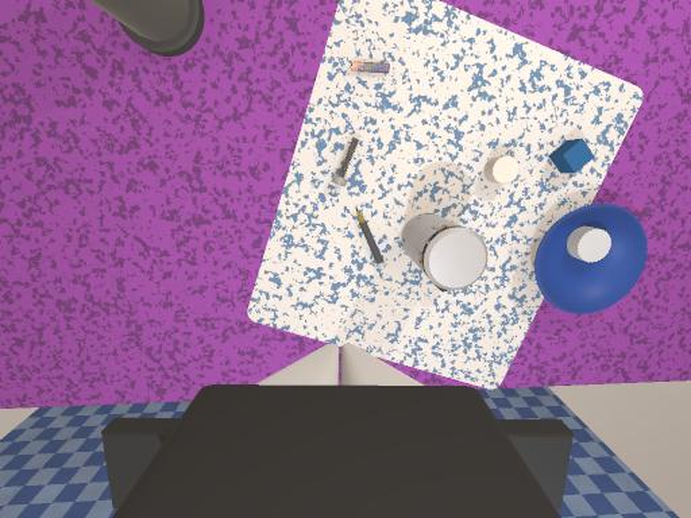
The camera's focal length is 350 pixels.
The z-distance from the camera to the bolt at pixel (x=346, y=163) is 43 centimeters.
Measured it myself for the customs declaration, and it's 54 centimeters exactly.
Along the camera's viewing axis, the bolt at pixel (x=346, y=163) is 54 centimeters out.
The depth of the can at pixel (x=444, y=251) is 43.9 centimeters.
